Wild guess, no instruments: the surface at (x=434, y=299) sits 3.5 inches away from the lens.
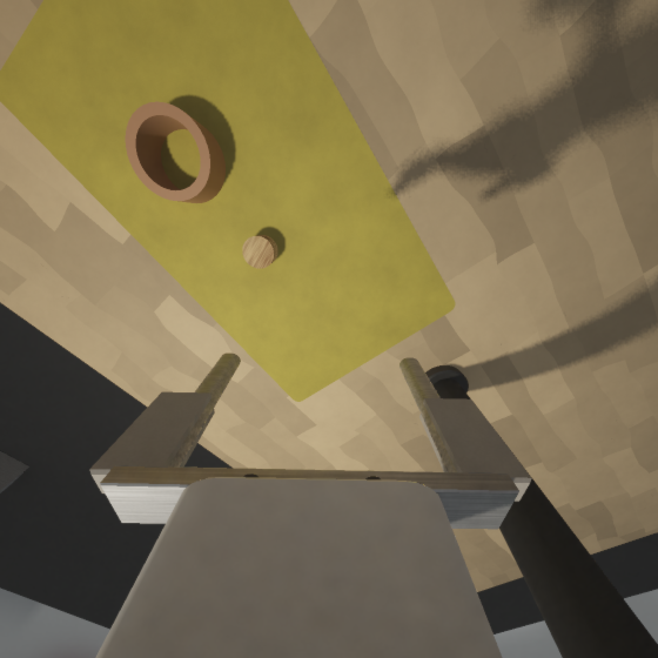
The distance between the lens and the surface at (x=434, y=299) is 16.4 inches.
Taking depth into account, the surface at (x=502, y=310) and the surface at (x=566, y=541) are 12.5 inches apart.
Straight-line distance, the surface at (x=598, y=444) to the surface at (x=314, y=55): 34.9 inches.
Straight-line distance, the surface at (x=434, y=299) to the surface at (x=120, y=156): 19.9 inches.
